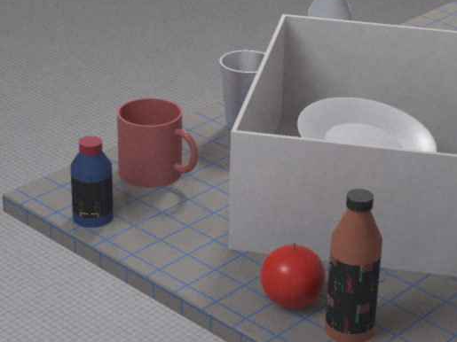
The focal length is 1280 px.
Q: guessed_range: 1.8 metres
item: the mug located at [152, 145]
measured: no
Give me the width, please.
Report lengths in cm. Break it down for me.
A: Depth: about 176.7 cm
Opposite edges: (118, 143), (195, 143)
Size in pixels = 195 - 118 = 77 px
True size = depth * size in pixels / focal length = 176.7 * 77 / 1280 = 10.6 cm
